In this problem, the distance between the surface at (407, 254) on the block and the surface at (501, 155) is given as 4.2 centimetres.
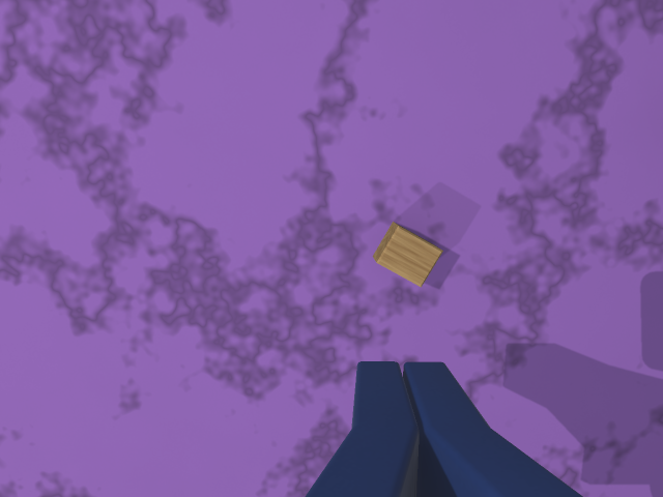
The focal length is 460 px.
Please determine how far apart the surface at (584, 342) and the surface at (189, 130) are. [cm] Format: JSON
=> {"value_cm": 14}
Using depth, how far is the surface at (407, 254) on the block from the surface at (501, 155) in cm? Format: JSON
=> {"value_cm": 4.2}
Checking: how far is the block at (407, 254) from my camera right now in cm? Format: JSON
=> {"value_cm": 13}
